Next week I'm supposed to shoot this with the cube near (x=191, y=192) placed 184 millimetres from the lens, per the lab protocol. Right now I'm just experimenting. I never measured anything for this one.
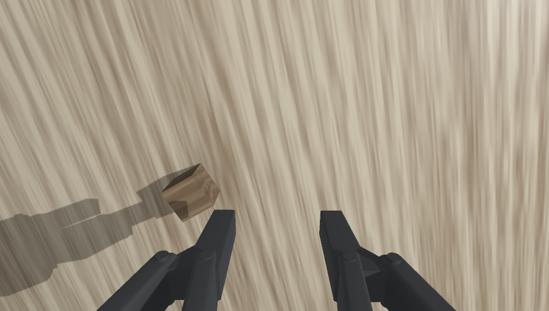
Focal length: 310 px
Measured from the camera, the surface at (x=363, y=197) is 268 millimetres away.
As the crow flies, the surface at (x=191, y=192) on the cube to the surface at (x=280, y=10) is 149 millimetres.
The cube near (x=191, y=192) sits 236 millimetres from the camera.
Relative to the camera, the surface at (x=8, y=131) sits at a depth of 253 millimetres.
